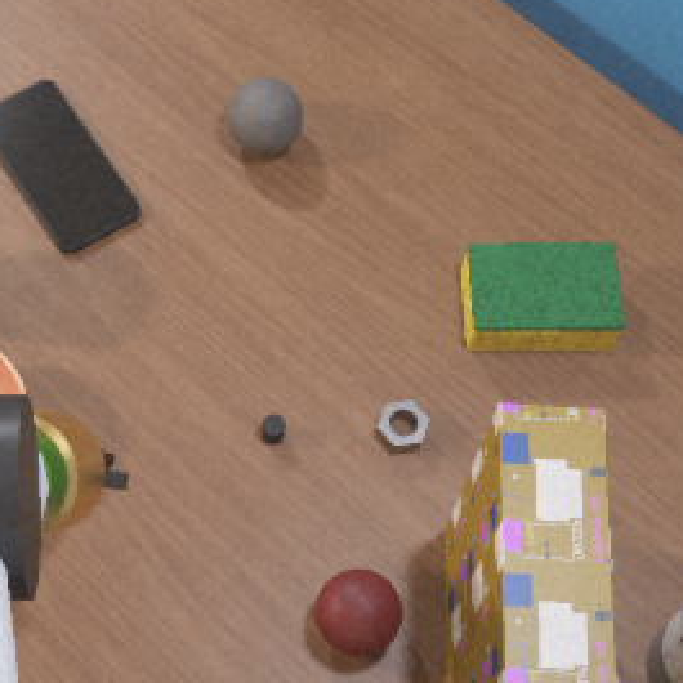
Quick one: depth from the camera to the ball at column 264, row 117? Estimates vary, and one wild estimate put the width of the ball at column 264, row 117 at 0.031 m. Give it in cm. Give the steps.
Real span ≈ 5.4 cm
Edges: (228, 115), (302, 115)
Apparent span = 302 - 228 = 74 px
Focal length ≈ 1520 px
Depth = focal length × real span / apparent span = 1520 × 5.4 / 74 = 110.9 cm
